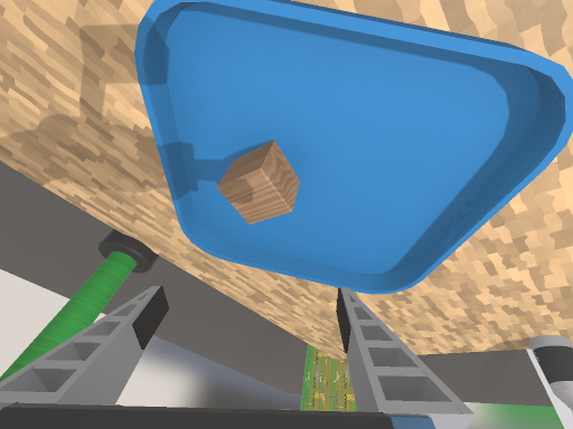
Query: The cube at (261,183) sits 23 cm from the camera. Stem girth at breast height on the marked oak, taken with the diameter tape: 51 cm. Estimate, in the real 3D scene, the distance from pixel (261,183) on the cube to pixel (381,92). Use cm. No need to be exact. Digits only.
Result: 14
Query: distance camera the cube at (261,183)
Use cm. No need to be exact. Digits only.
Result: 23
